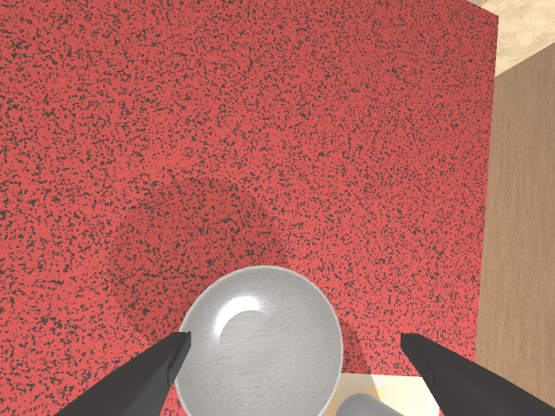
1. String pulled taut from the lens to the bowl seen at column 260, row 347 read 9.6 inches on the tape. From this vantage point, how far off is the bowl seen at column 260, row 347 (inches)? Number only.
9.6
